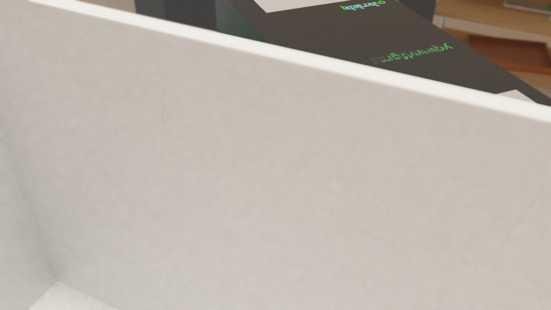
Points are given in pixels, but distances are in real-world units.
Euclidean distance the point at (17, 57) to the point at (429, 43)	15.8 cm
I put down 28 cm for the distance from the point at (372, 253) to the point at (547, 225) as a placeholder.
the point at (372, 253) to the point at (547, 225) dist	3.8 cm
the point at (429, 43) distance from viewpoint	22.4 cm
